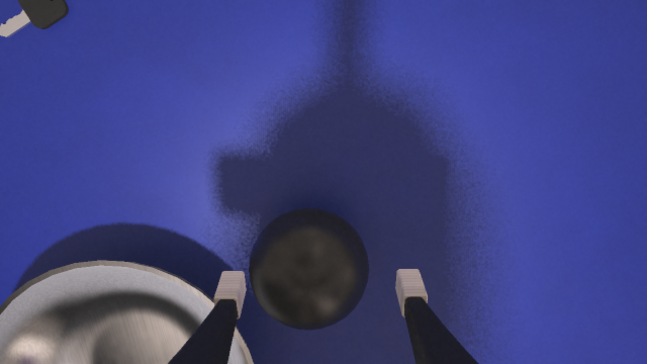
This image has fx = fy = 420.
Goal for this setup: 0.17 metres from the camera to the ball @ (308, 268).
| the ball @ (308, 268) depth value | 0.203 metres |
